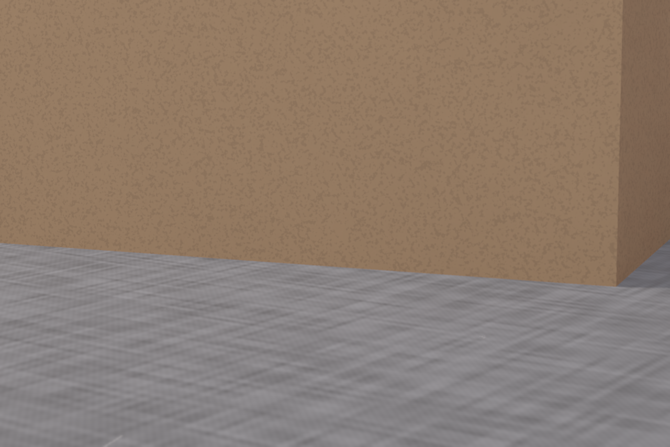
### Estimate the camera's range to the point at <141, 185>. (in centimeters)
52.4 cm.

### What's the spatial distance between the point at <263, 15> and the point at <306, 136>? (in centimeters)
My estimate is 4.4 cm.

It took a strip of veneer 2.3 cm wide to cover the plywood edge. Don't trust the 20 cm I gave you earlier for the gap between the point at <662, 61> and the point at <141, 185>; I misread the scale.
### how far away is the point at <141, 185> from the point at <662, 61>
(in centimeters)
~19.4 cm

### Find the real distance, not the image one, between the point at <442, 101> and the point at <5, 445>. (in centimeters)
Somewhere around 22 cm.

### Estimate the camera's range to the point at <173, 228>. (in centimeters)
I'd estimate 52.1 cm.

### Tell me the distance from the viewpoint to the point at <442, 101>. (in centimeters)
Close to 47.4 cm.

